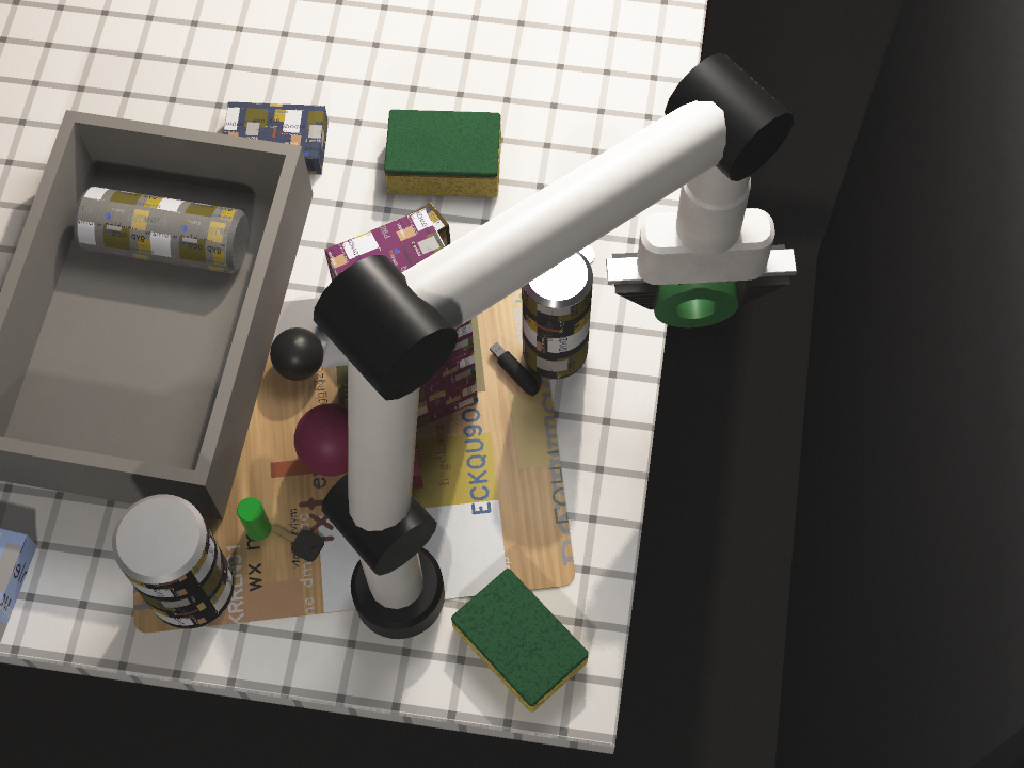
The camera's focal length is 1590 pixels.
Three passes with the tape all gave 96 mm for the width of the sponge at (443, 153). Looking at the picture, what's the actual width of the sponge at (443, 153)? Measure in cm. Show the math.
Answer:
Actual size ≈ 9.6 cm (your figure)
So the width is 9.6 cm.
